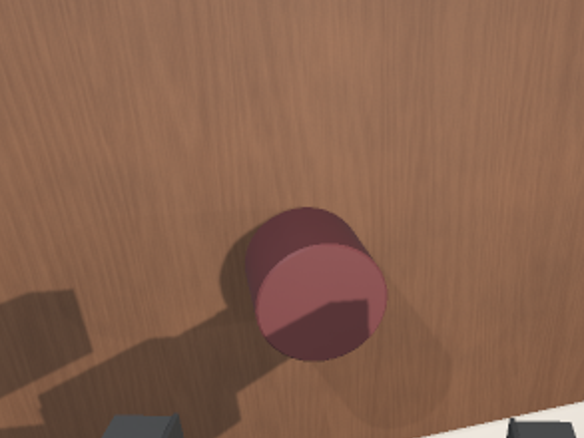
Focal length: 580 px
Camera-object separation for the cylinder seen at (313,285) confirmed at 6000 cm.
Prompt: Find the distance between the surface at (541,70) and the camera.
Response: 23.2 cm

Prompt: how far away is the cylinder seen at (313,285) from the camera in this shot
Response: That 6000 cm doesn't fit this picture. I'd estimate 20.6 cm.

